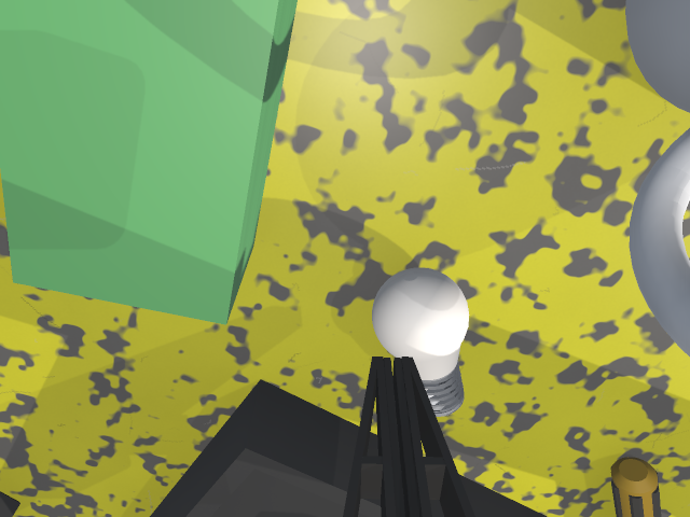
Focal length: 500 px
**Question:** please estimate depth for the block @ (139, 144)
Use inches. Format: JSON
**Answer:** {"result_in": 3.8}

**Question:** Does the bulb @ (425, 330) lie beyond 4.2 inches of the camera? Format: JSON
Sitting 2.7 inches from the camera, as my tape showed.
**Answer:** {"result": false}

